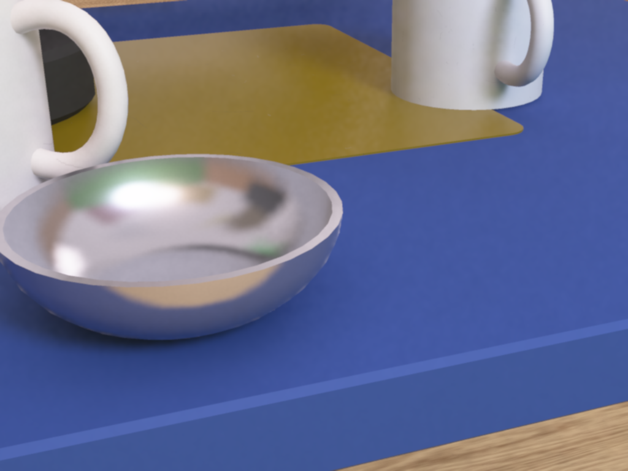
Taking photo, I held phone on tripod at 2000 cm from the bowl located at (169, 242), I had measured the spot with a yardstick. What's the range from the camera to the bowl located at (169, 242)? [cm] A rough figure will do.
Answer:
I think there's been a mix-up: it looks like 32 cm, not 2000 cm.
